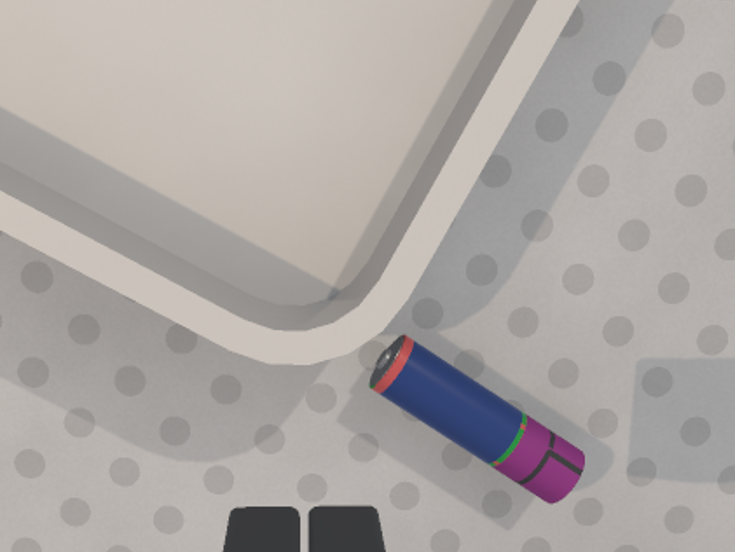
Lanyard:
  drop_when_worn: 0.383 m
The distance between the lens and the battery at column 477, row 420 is 0.203 m.
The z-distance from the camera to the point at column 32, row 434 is 0.211 m.
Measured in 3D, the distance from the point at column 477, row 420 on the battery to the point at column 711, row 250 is 0.067 m.
